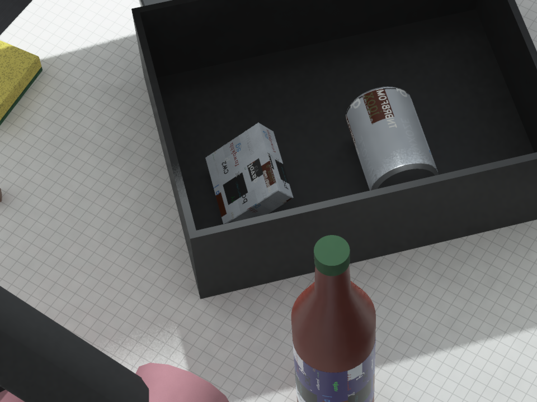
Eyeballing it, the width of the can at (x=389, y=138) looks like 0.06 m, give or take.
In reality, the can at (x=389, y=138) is 0.07 m wide.
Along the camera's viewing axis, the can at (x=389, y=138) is 1.64 m out.
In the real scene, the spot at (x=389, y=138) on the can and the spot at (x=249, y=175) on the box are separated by 0.15 m, point to point.
